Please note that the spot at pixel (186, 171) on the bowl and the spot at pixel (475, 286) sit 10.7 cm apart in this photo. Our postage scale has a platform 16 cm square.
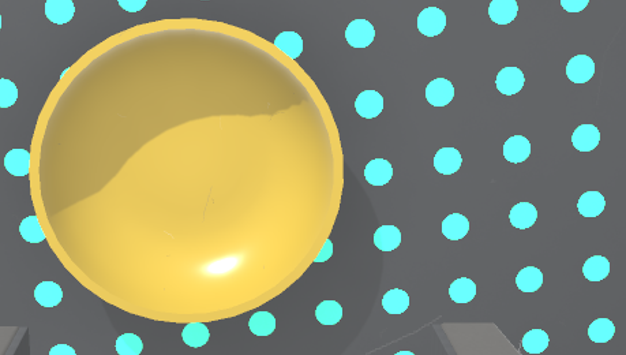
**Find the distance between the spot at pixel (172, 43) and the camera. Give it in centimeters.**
24.9 cm.

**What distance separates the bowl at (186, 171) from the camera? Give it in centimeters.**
26.8 cm.

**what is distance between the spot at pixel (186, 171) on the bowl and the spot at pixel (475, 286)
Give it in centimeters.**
10.7 cm.

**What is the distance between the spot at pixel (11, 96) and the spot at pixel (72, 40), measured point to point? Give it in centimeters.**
2.7 cm.

